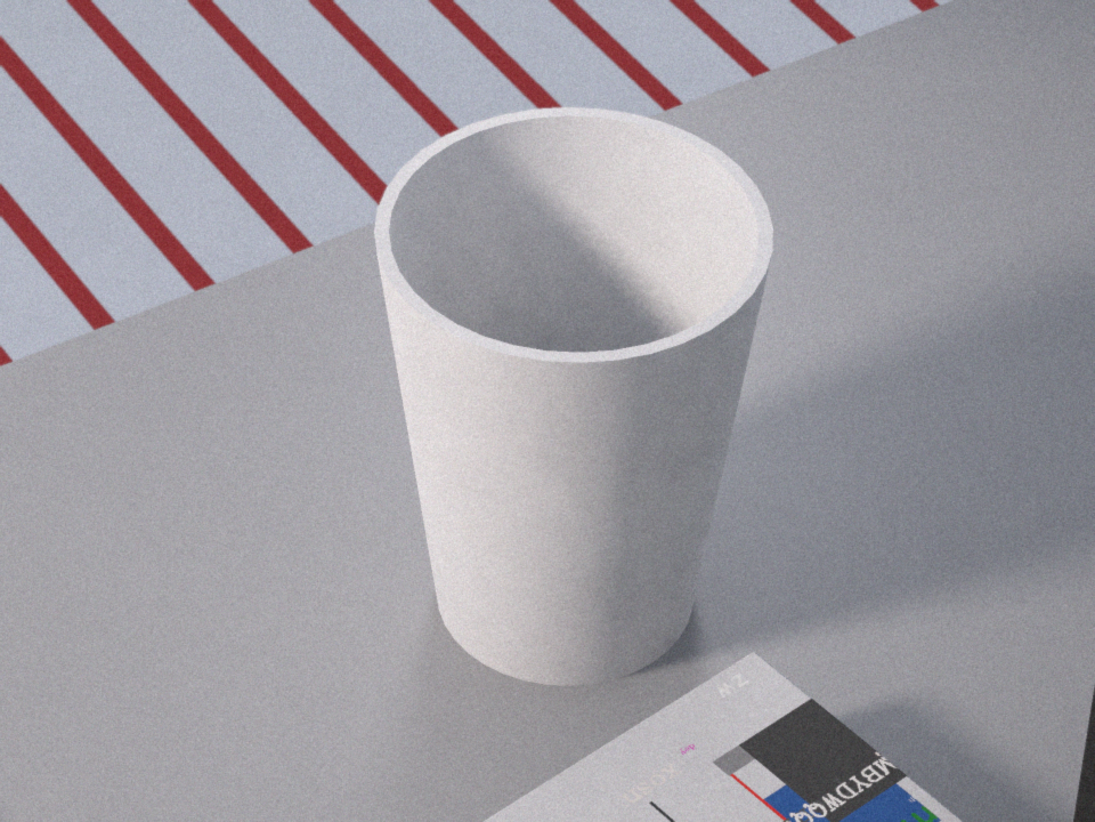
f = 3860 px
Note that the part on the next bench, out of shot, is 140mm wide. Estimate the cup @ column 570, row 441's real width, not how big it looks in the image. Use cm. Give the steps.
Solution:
Distance ≈ 79.1 cm
Edges: (406, 423), (747, 364)
Size in pixels = √((747 - 406)² + (423 - 364)²) = 346 px
Actual size = distance × size in pixels / focal length = 79.1 × 346 / 3860 = 7.1 cm
